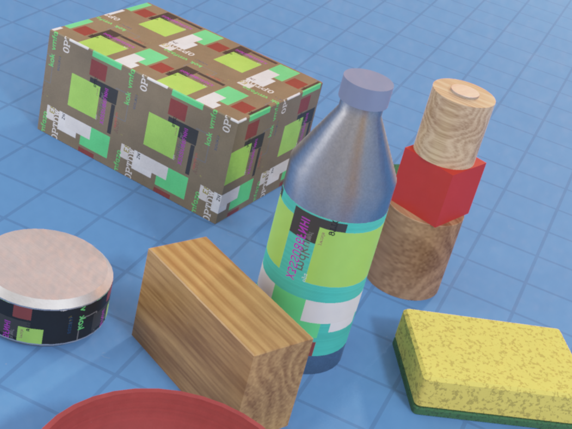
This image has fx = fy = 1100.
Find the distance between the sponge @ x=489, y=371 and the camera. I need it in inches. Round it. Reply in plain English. 27 inches.
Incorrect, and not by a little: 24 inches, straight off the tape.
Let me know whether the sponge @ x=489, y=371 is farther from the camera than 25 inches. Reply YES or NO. NO
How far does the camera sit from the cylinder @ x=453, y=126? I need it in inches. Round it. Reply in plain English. The camera is 25 inches from the cylinder @ x=453, y=126.
